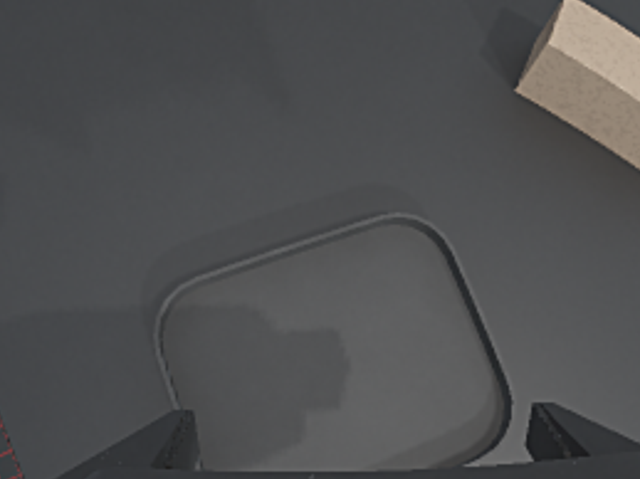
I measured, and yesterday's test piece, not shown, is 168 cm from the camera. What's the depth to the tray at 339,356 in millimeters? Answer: 268
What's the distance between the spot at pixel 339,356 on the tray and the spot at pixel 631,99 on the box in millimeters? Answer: 232
